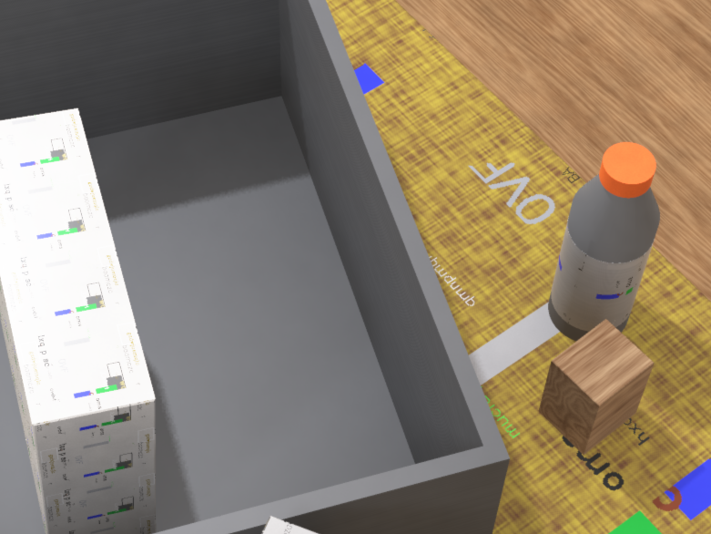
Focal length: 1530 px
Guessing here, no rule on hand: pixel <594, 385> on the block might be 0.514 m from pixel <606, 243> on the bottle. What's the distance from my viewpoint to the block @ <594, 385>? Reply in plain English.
0.892 m.
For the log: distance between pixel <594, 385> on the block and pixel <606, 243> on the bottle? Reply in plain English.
~0.083 m
